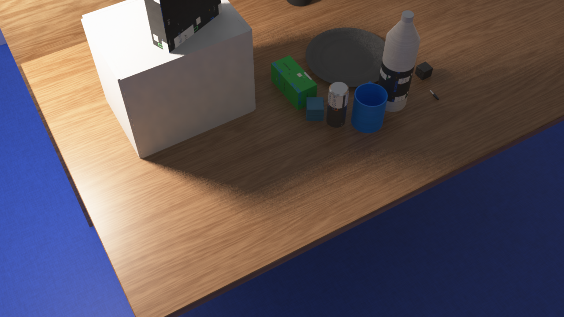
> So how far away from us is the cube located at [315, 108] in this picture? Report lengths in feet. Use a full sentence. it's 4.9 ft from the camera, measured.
Relative to the camera, the cube located at [315, 108] sits at a depth of 4.9 ft.
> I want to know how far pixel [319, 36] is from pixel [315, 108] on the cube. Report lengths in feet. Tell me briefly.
Straight-line distance, pixel [315, 108] on the cube to pixel [319, 36]: 1 ft.
